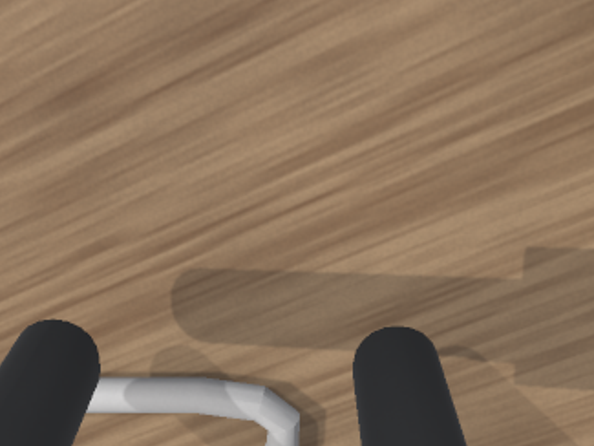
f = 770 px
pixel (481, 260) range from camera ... 0.136 metres
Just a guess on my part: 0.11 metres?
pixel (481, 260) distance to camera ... 0.136 metres
